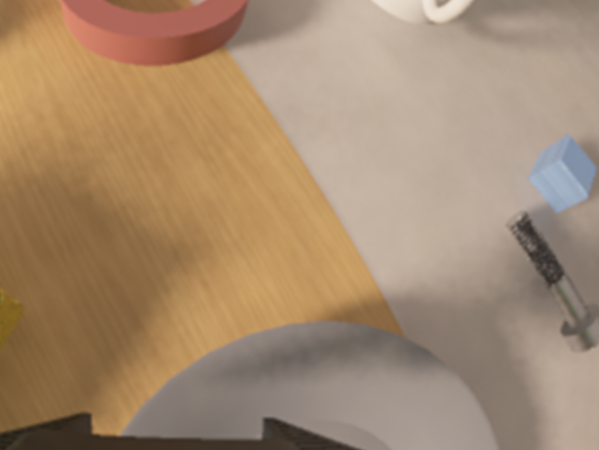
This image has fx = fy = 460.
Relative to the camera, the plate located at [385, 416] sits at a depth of 8 in.
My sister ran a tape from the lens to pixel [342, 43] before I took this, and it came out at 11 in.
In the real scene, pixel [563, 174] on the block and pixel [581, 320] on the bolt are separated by 4 in, point to point.
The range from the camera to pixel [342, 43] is 11 in.
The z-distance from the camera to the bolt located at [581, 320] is 10 in.
